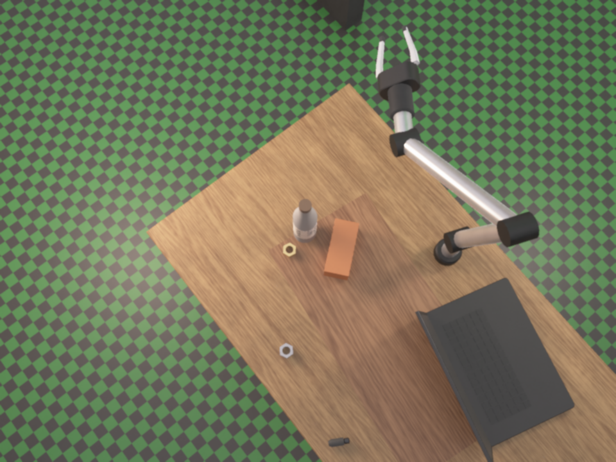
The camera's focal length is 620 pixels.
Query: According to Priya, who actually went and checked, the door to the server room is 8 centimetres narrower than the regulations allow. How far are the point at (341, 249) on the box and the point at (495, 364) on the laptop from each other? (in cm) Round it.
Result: In the real scene, the point at (341, 249) on the box and the point at (495, 364) on the laptop are separated by 48 centimetres, point to point.
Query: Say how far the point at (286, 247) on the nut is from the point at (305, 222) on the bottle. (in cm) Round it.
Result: Measured point to point, the point at (286, 247) on the nut and the point at (305, 222) on the bottle are 16 centimetres apart.
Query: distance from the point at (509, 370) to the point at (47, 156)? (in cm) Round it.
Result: The point at (509, 370) and the point at (47, 156) are 187 centimetres apart.
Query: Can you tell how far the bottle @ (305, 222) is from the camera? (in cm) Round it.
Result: The bottle @ (305, 222) is at a depth of 149 centimetres.
